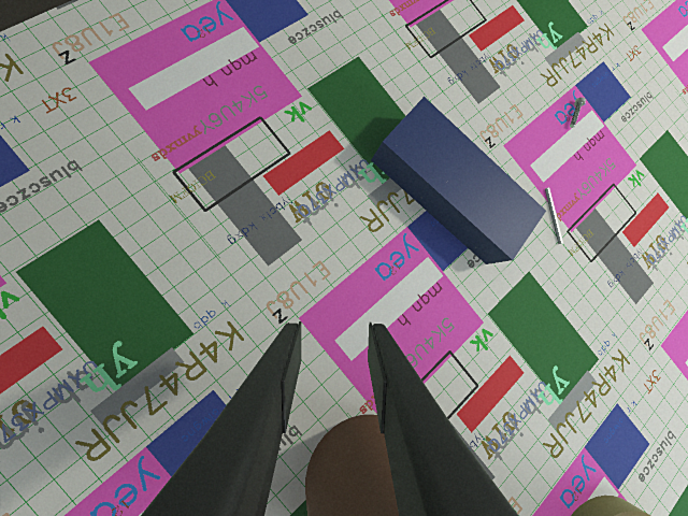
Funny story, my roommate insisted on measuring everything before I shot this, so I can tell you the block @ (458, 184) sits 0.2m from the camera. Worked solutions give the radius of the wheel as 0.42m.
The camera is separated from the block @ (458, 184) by 0.2m.
